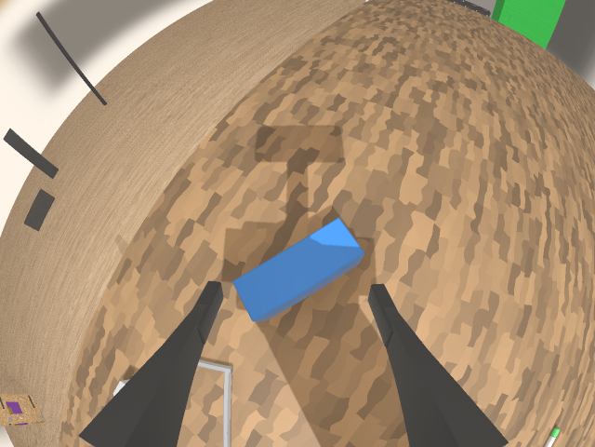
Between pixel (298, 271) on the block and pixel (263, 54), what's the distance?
Around 2142 mm

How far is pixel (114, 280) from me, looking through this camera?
Around 171 mm

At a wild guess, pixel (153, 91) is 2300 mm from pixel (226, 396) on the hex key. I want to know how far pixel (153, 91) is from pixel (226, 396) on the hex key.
Around 2485 mm

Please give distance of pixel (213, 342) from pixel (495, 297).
Around 208 mm

